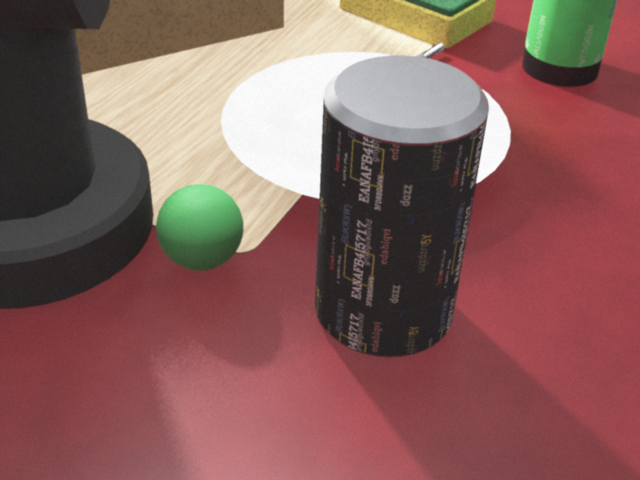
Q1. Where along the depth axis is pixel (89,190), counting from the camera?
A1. Depth: 44.3 cm.

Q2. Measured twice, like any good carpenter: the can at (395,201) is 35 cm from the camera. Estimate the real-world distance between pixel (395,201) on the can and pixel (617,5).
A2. 45.5 cm

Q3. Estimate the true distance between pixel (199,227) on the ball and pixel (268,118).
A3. I get 14.5 cm.

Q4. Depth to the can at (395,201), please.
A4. That's given as 35 cm.

